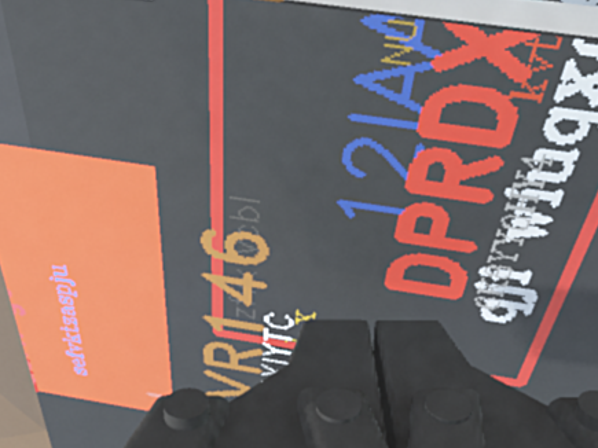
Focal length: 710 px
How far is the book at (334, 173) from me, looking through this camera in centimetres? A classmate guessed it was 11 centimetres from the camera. 8.8 centimetres
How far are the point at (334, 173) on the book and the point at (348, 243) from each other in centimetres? 1.2 centimetres
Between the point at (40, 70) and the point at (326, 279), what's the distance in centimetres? 4.6 centimetres
